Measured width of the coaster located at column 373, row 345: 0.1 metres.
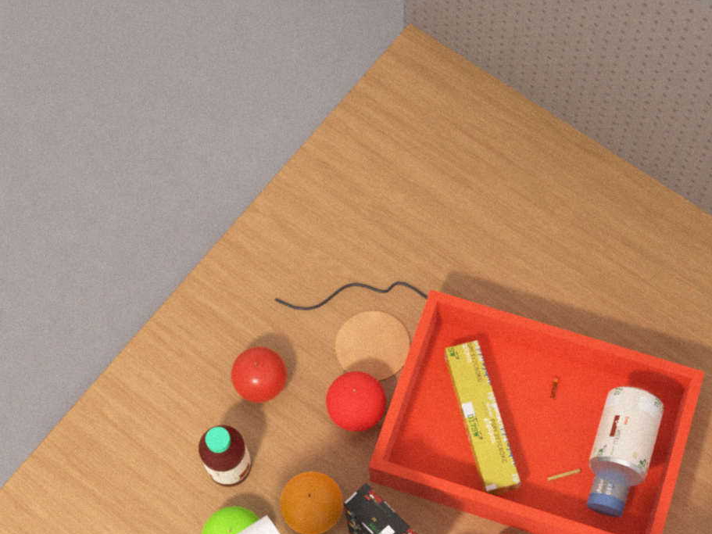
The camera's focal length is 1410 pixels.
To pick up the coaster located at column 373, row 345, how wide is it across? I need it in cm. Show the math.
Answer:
True size = 10.0 cm (from the question)
Answer: 10.0 cm
